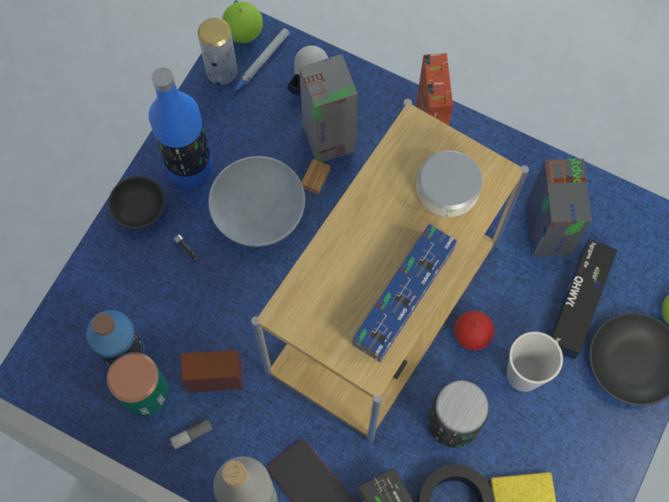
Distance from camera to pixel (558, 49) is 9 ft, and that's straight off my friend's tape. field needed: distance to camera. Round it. 9 ft.
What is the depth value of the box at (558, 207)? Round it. 5 ft.
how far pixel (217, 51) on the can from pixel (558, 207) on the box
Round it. 2 ft.
